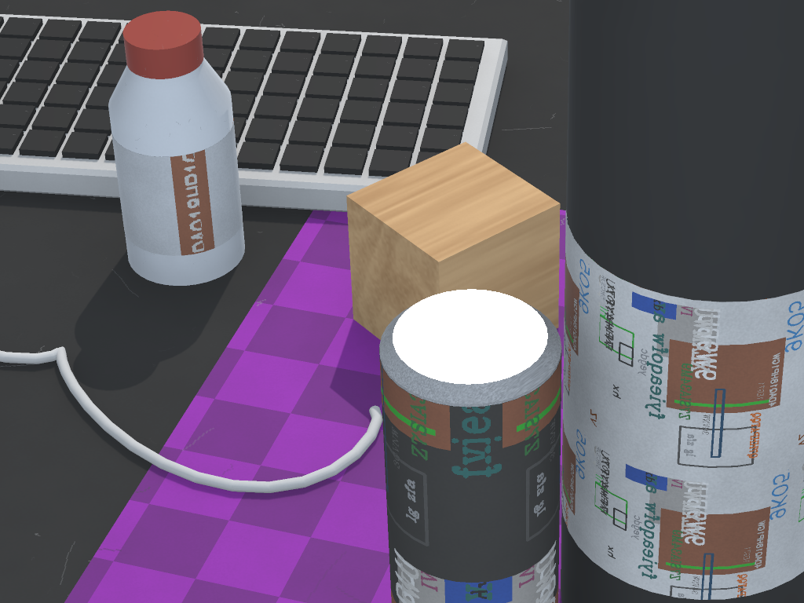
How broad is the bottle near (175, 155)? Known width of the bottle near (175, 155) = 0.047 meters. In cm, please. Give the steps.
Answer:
True span ≈ 4.7 cm (as stated)
No estimate is needed, so the answer is 4.7 cm.
